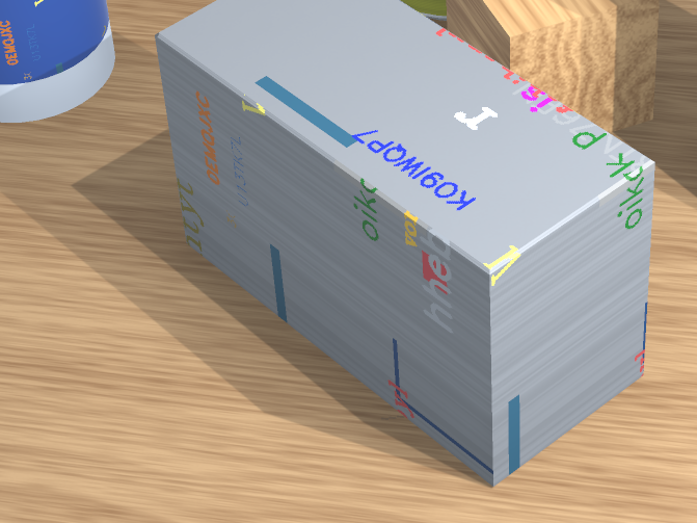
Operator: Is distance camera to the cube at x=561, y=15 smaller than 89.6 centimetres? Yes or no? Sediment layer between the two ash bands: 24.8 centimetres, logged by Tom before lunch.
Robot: Yes.
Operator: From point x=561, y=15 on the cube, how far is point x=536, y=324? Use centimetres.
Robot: 12.4 centimetres.
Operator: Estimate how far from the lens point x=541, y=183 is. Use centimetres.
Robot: 50.9 centimetres.
